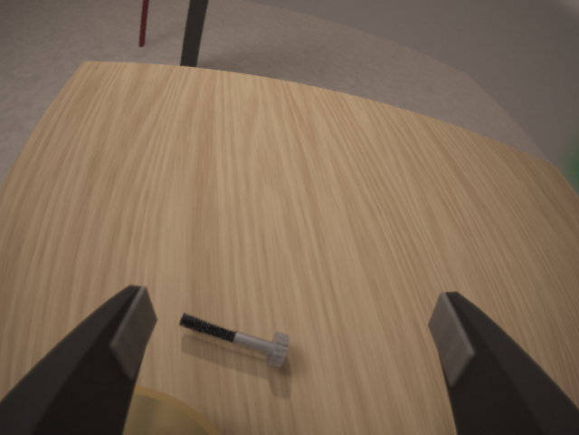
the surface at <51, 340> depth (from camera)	13 cm
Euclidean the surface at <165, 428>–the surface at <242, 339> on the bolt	6 cm
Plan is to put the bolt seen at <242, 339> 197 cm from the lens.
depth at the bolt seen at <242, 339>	15 cm
